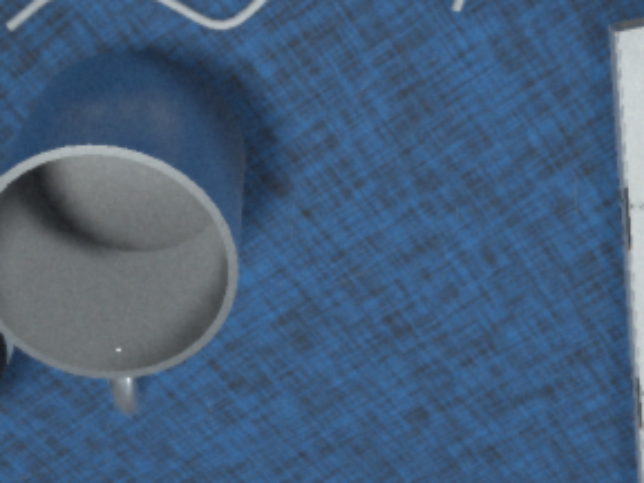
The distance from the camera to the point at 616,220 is 16.5 inches.
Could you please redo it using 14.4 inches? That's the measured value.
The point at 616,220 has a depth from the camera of 14.4 inches.
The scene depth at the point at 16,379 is 15.3 inches.
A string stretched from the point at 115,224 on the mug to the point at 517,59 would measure 5.6 inches.
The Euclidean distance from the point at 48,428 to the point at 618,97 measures 9.4 inches.
